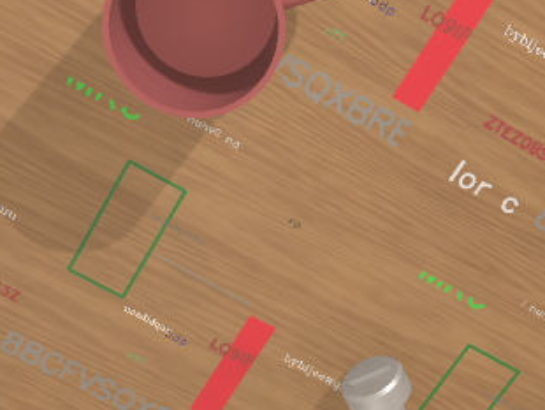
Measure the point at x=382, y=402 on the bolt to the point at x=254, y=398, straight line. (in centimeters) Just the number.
8.4

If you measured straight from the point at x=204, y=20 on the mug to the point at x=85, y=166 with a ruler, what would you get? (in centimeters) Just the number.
10.7

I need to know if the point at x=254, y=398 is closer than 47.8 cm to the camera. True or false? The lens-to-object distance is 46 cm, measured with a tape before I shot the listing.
true

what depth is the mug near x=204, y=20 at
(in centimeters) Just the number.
37.5

